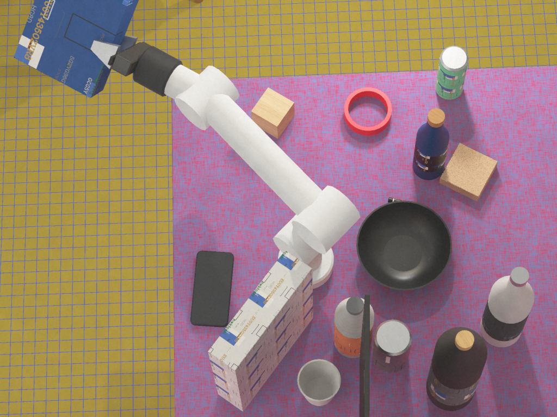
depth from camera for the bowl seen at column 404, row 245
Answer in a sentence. I'd say 299 centimeters.
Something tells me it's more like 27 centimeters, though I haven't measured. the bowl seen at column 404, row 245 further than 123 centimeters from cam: yes
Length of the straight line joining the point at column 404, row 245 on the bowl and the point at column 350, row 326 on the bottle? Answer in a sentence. They're about 28 centimeters apart.
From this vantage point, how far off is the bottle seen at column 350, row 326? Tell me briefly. Close to 277 centimeters.
